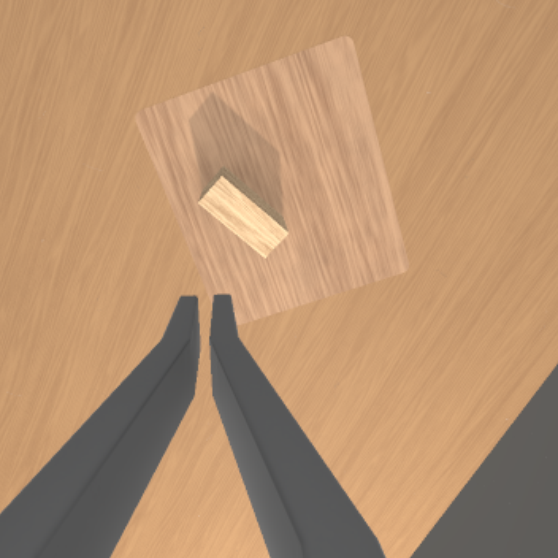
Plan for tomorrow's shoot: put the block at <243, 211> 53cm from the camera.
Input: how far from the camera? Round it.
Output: 42cm
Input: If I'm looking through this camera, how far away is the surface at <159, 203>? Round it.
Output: 47cm
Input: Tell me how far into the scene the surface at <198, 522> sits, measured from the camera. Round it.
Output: 67cm
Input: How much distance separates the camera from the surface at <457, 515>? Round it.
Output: 187cm
